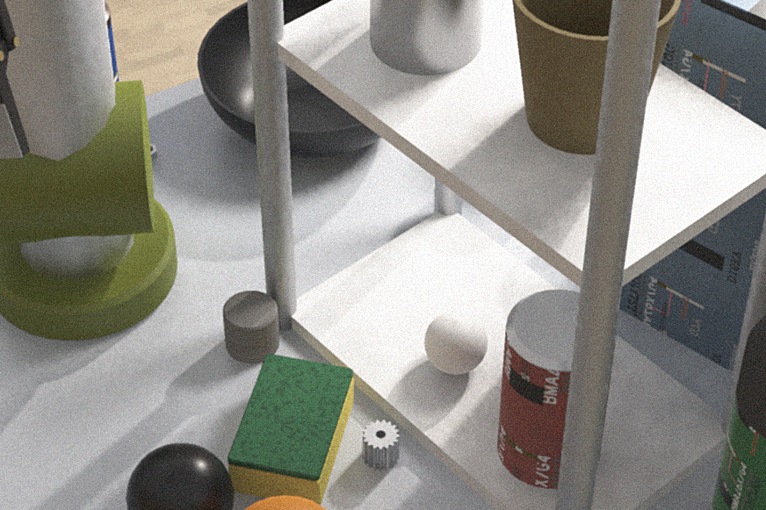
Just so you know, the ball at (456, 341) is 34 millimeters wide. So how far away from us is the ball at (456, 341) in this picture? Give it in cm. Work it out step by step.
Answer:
Physical size: about 3.4 cm (as stated)
Edge pixels: (424, 341), (487, 341)
Size in pixels = 487 - 424 = 63 px
Focal length: about 1740 px
Depth = focal length * physical size / size in pixels = 1740 * 3.4 / 63 = 93.9 cm
